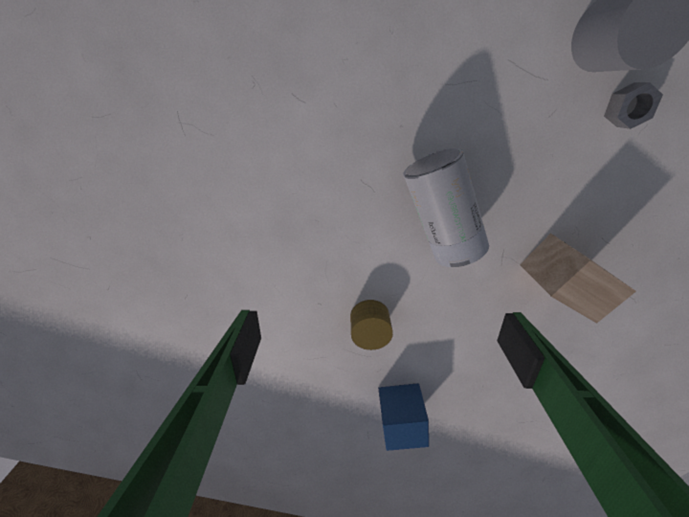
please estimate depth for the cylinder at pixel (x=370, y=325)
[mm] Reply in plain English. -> It's about 221 millimetres away.
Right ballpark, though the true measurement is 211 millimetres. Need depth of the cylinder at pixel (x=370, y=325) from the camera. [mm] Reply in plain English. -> No need to estimate: it's 211 millimetres.
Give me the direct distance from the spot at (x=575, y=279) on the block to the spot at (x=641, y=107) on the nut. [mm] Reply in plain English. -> 94 millimetres
